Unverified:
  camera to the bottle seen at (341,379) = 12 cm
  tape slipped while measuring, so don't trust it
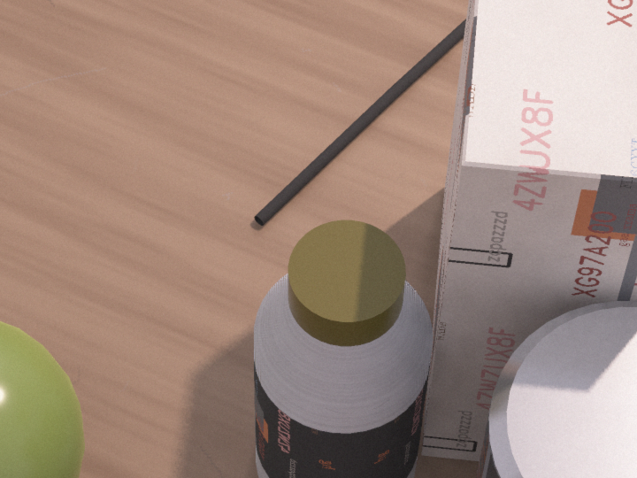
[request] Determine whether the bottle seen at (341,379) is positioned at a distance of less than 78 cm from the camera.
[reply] Yes.
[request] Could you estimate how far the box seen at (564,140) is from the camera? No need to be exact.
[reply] Roughly 51 cm.
